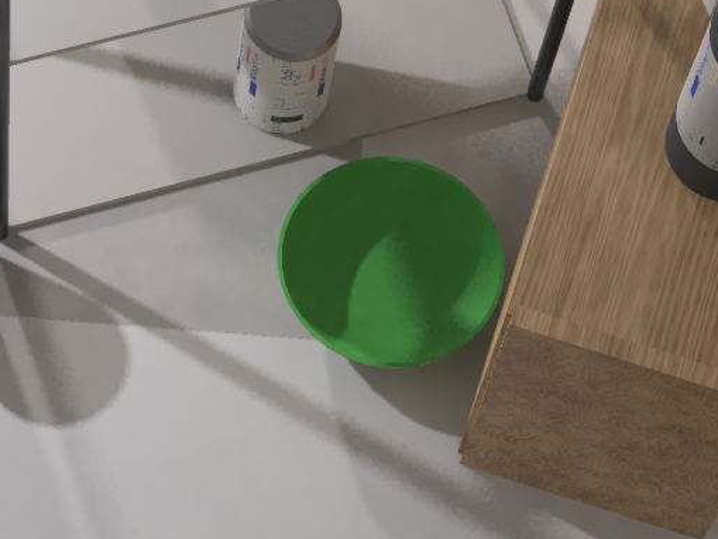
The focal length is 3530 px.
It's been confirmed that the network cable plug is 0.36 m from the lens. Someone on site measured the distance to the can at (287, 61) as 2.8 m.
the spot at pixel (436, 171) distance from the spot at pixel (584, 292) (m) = 0.33
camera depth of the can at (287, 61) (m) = 2.8
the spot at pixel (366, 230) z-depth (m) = 2.9
